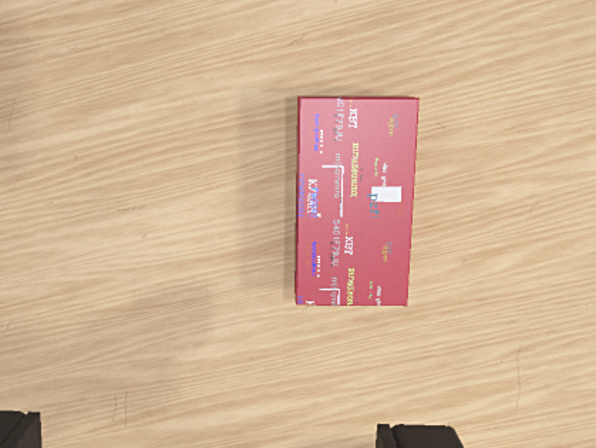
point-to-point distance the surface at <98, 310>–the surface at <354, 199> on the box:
6 inches.
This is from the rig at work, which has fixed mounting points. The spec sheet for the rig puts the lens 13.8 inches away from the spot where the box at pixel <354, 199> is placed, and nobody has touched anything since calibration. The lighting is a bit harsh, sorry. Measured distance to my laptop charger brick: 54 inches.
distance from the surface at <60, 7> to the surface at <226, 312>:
7 inches.
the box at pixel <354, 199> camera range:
13.8 inches.
